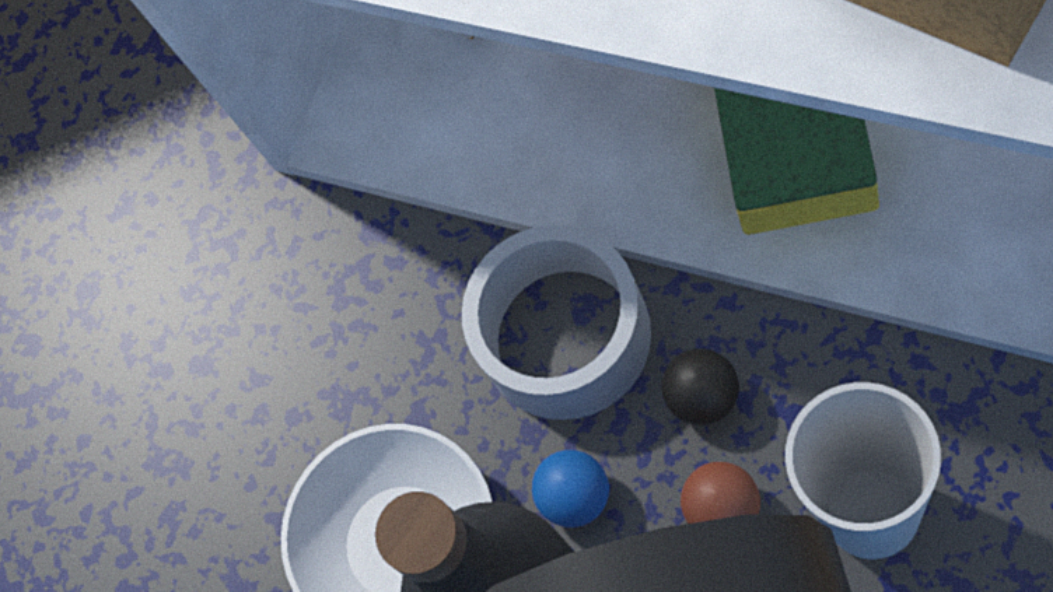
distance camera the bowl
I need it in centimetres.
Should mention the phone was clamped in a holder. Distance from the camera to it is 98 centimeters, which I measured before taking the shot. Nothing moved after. 98
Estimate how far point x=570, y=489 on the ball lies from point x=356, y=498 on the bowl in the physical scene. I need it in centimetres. 13
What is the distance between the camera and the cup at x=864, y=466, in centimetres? 92
